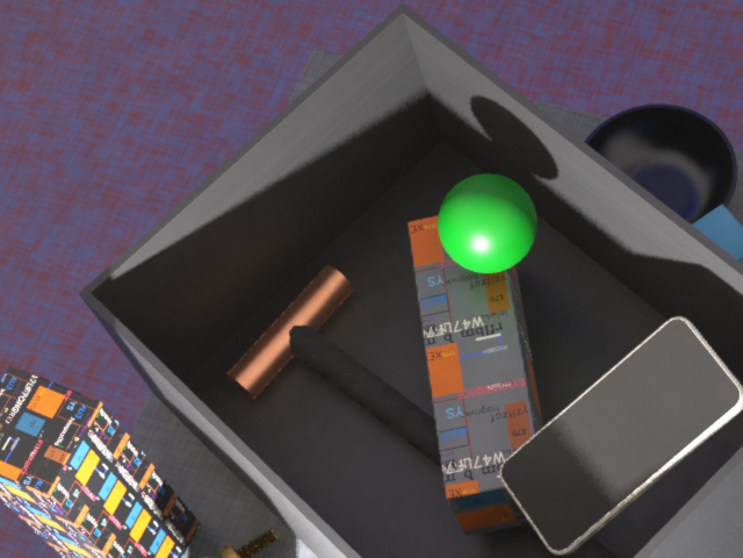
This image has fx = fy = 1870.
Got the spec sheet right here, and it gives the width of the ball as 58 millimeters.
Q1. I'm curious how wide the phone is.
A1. around 69 millimeters

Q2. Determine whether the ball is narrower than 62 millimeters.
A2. yes

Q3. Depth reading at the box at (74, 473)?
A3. around 1022 millimeters

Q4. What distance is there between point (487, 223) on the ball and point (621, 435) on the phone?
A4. around 150 millimeters

